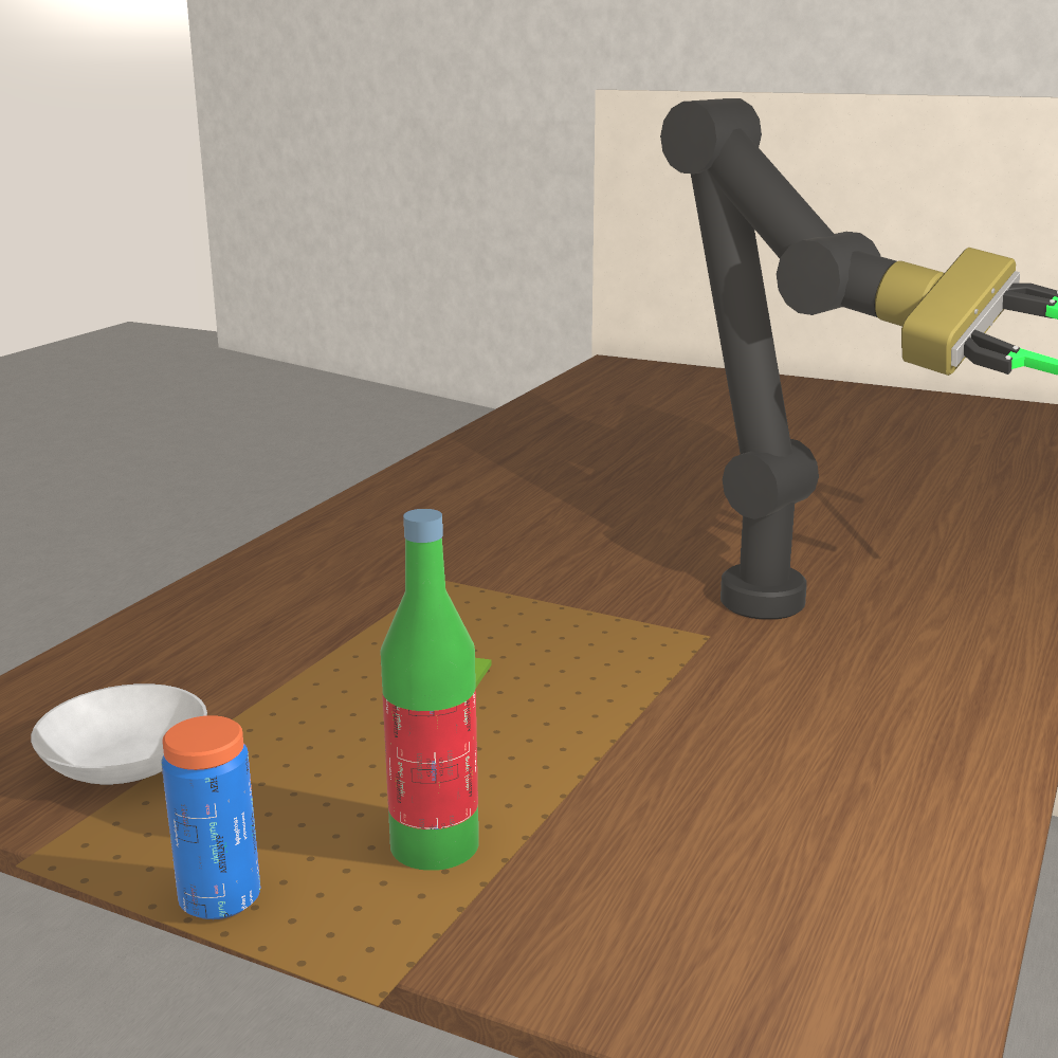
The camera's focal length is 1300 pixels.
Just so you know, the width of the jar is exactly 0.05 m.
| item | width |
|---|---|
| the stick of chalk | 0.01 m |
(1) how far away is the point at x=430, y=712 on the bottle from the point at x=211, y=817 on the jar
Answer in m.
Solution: 0.146
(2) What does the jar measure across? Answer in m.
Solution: 0.05
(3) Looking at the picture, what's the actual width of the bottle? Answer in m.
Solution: 0.06
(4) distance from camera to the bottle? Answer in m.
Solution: 0.819
